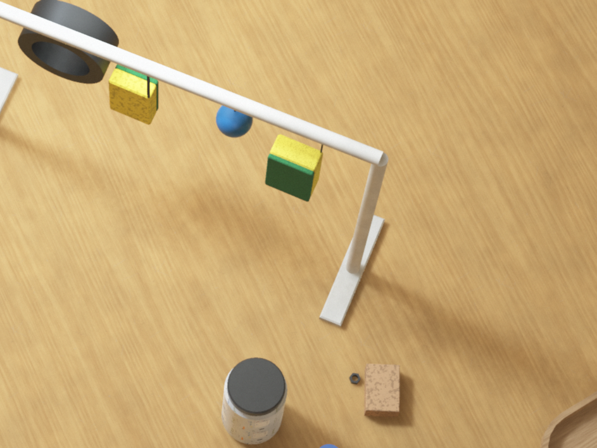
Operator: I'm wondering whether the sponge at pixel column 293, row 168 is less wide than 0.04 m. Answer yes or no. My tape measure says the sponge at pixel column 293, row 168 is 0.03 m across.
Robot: yes
